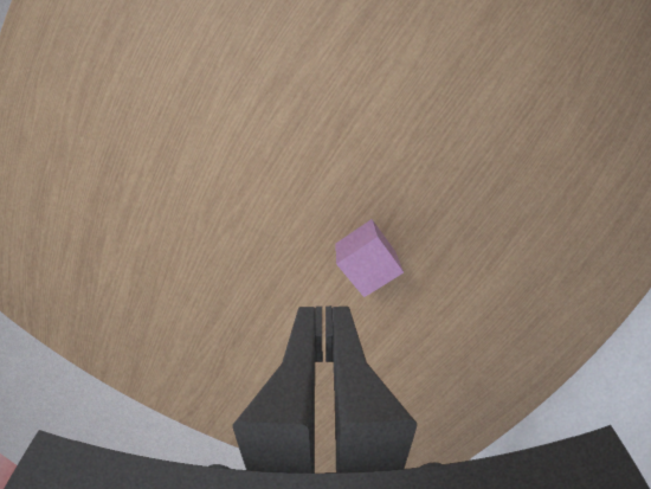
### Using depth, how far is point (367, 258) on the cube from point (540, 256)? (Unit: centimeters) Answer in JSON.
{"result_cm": 15.9}

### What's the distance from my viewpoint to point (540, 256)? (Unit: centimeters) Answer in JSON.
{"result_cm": 26.1}

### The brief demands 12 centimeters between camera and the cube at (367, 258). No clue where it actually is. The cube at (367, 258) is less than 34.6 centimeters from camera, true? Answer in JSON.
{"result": true}

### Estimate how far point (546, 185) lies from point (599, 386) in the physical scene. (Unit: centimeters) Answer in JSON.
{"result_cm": 44.3}

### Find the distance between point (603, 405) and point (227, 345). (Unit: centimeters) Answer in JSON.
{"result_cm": 57.3}

